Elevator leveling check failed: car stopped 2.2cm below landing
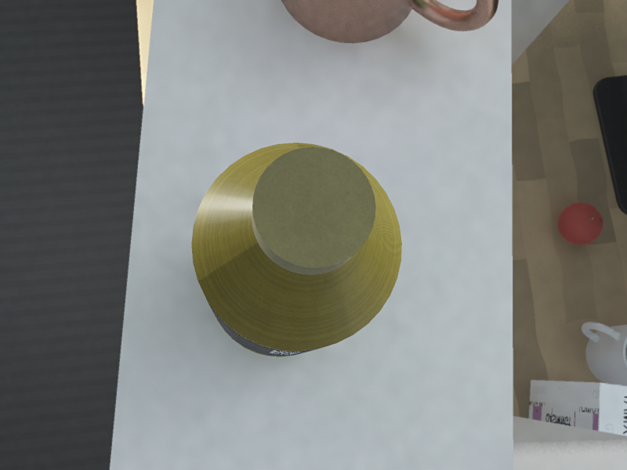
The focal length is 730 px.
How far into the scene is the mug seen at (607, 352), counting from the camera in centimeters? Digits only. 99.2
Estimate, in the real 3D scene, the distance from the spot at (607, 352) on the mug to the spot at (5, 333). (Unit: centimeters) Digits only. 129.1
